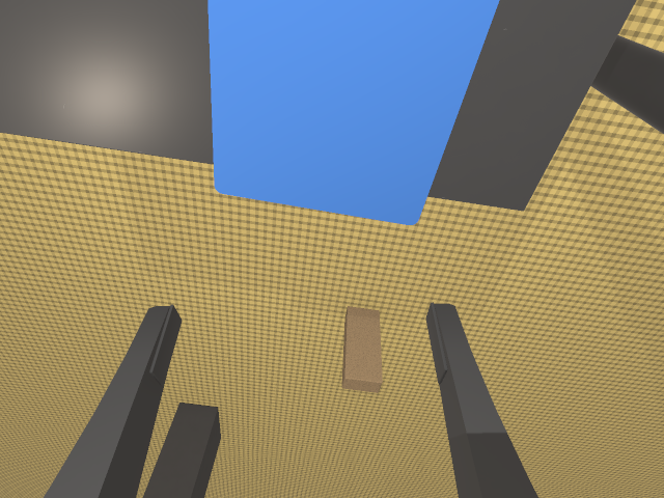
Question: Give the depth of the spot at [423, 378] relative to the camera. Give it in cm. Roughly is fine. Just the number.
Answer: 205

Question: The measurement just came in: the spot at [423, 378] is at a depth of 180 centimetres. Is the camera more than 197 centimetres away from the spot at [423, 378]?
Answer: no

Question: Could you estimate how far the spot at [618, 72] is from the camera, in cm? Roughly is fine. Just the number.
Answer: 57

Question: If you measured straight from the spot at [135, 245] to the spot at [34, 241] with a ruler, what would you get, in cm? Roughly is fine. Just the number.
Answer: 37

